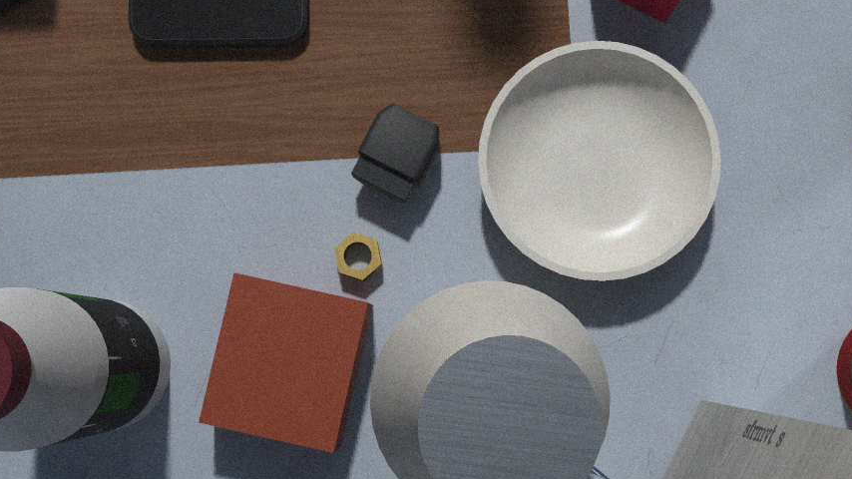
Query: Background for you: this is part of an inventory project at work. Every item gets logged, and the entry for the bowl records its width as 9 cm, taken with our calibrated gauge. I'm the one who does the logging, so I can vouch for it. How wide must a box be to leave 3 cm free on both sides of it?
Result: 15 cm
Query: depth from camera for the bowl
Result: 41.6 cm
